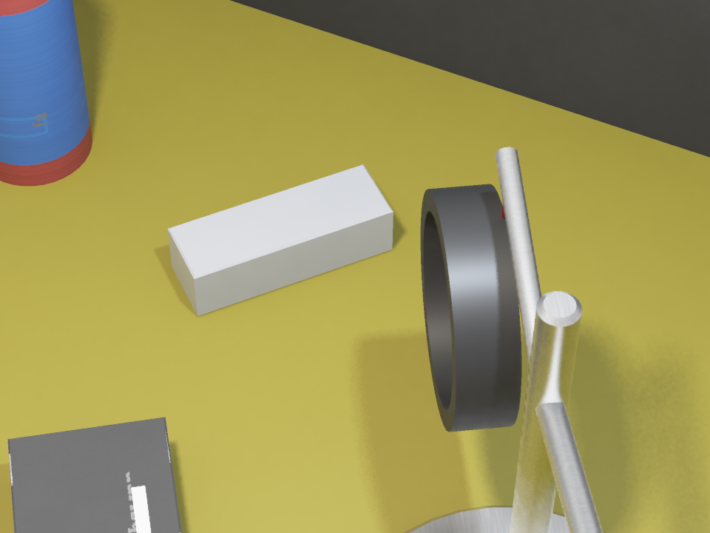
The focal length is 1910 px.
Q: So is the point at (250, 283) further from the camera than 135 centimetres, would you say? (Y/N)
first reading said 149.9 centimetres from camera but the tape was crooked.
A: N
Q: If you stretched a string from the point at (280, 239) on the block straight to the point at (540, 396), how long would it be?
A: 28.5 centimetres
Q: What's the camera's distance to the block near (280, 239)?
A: 88.4 centimetres
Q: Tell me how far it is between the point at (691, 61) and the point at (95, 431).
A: 33.7 centimetres
